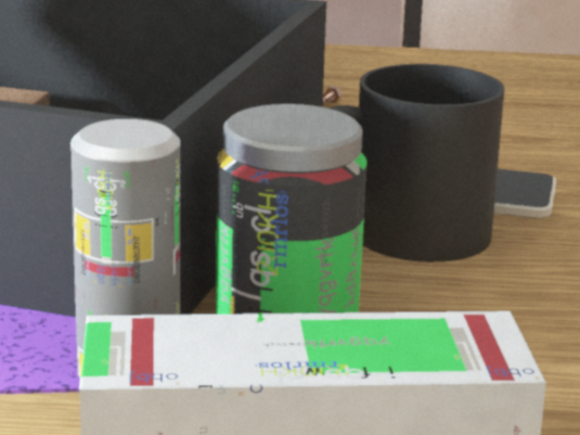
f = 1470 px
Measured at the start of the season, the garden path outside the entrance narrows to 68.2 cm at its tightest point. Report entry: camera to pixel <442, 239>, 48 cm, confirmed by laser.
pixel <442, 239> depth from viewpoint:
48 cm
